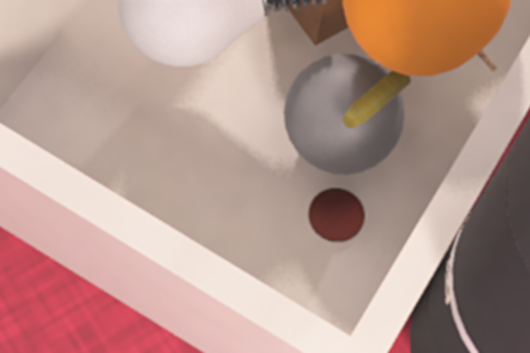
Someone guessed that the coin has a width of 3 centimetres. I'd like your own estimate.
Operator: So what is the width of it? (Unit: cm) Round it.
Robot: 2 centimetres
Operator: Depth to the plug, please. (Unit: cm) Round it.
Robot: 47 centimetres
